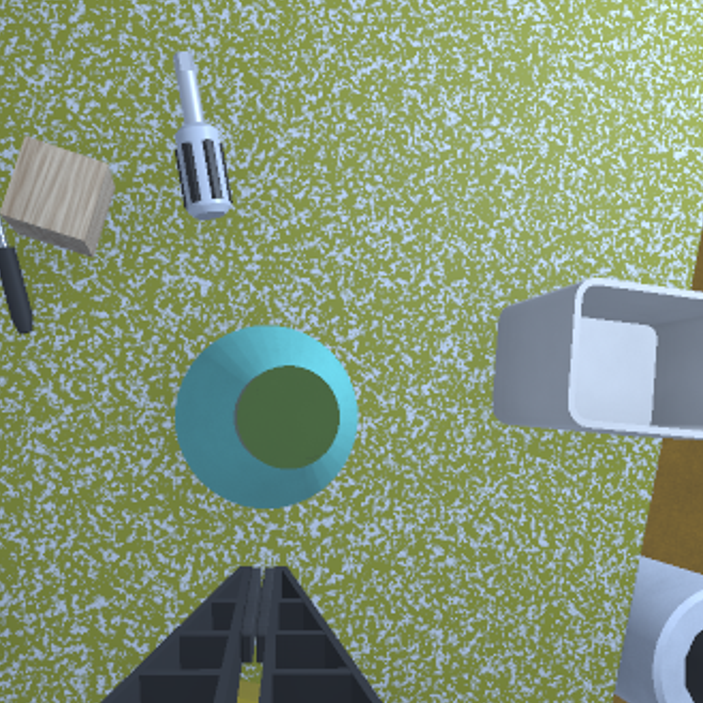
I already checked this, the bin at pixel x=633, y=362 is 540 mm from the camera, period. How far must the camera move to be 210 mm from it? 330 mm
